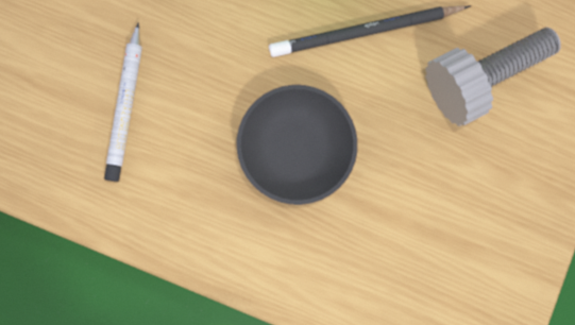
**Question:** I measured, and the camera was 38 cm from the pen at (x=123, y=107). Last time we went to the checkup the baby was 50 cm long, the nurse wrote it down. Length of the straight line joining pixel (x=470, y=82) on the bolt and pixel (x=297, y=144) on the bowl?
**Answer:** It comes to 12 cm.

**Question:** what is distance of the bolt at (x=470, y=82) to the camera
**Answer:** That's 35 cm.

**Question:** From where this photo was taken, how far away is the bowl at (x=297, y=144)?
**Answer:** That's 39 cm.

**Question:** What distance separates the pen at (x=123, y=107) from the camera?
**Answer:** Depth: 38 cm.

